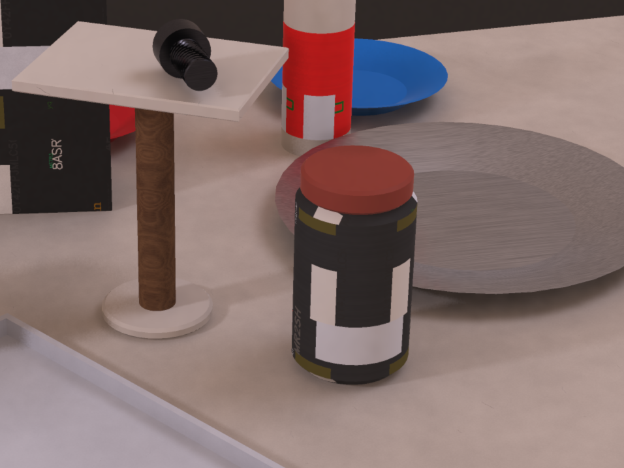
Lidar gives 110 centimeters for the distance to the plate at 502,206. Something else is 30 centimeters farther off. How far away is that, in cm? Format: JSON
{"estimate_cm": 140}
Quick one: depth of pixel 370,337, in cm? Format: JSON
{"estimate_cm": 90.4}
